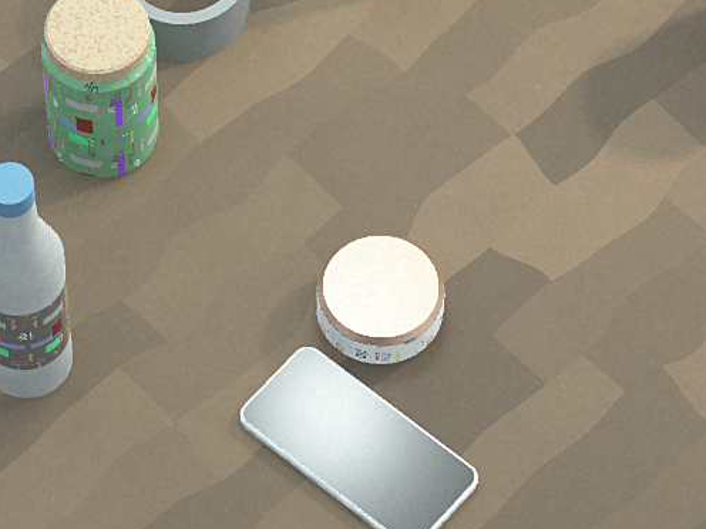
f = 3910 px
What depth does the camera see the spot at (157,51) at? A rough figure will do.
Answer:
Its depth is about 2.7 m.
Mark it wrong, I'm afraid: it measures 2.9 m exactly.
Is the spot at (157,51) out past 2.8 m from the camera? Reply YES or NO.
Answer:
YES
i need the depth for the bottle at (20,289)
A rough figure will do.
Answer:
That's 2.6 m.
